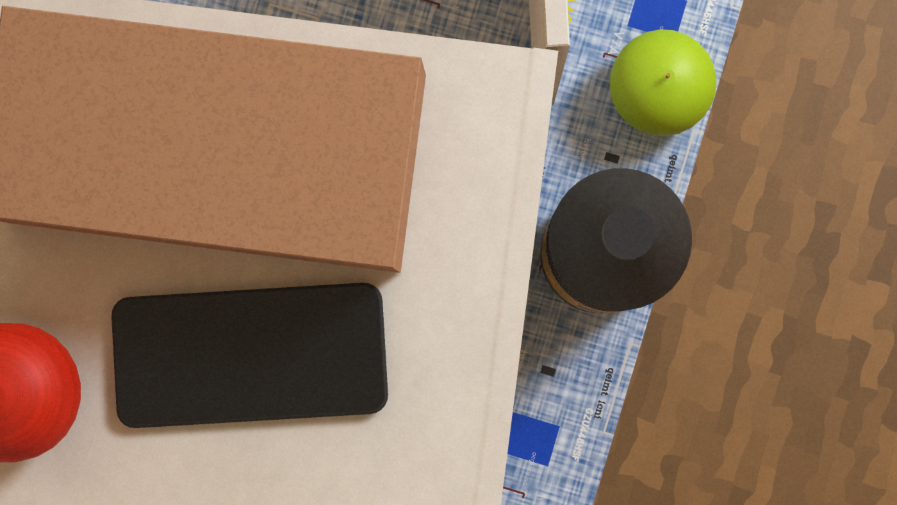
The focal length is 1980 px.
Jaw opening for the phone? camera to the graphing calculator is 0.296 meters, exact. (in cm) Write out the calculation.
Distance ≈ 114.2 cm
Opposite edges: (245, 290), (253, 420)
Size in pixels = sqrt((253 - 245)^2 + (420 - 290)^2) = 130 px
Real size = distance * size in pixels / focal length = 114.2 * 130 / 1980 = 7.5 cm
